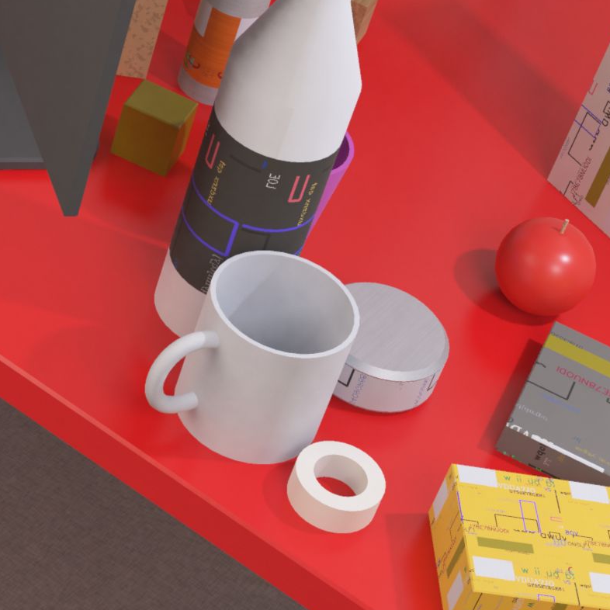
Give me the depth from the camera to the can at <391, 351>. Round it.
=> It's 48 inches away.
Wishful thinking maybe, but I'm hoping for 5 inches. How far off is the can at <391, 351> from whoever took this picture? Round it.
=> The can at <391, 351> sits about 48 inches away.
